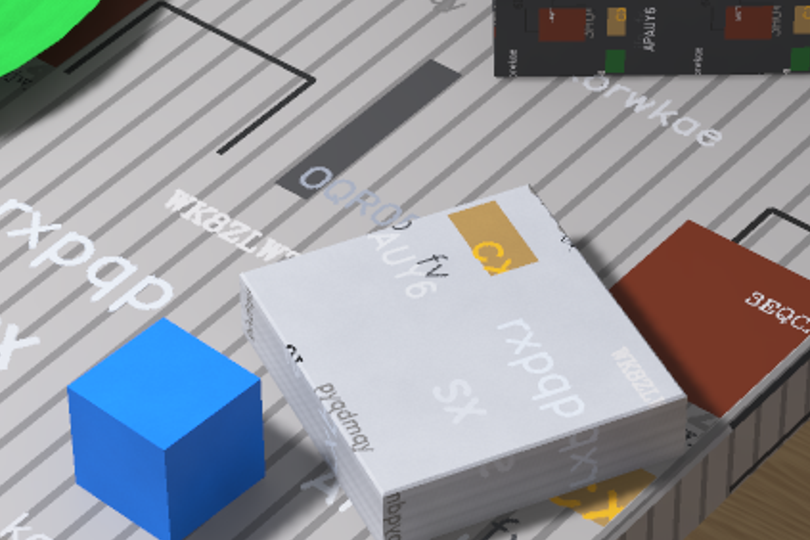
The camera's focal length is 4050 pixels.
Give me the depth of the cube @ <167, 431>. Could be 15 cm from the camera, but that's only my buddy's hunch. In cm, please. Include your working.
Actual size ~ 5.7 cm
Edges: (86, 492), (246, 370)
Apparent size = sqrt((246 - 86)**2 + (492 - 370)**2) = 201 px
Depth = focal length * actual size / apparent size = 4050 * 5.7 / 201 = 114.9 cm
